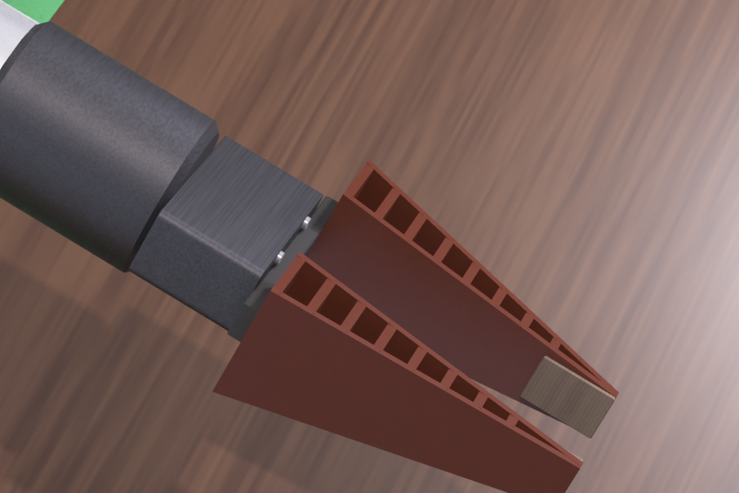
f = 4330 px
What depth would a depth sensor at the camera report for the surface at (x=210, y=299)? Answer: around 1.39 meters
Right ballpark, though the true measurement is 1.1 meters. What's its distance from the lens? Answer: 1.1 meters
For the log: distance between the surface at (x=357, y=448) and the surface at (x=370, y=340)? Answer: around 0.17 meters
